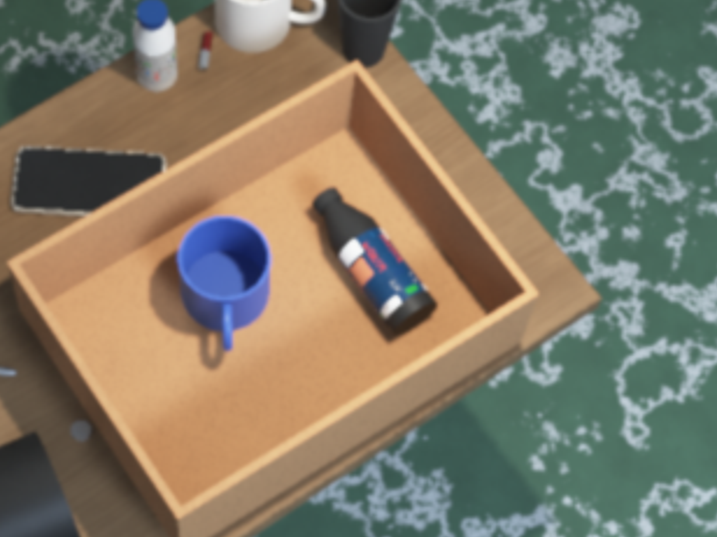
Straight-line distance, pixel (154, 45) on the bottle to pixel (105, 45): 1.01 m.
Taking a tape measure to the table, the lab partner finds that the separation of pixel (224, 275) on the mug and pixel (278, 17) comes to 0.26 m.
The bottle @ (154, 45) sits 1.78 m from the camera.
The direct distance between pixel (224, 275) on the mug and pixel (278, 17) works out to 0.26 m.
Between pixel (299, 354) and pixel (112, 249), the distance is 0.2 m.
